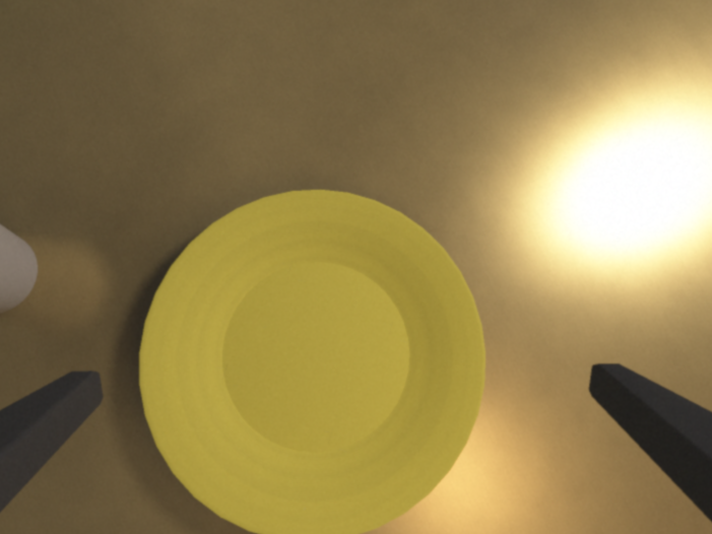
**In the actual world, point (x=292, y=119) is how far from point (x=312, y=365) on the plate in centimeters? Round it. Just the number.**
21

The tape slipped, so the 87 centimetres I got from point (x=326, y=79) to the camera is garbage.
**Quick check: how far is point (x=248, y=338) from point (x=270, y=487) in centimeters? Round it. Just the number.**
11

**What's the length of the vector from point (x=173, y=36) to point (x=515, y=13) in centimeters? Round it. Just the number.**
31

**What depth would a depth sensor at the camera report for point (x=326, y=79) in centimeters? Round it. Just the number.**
40

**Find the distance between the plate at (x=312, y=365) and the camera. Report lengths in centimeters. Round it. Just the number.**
35

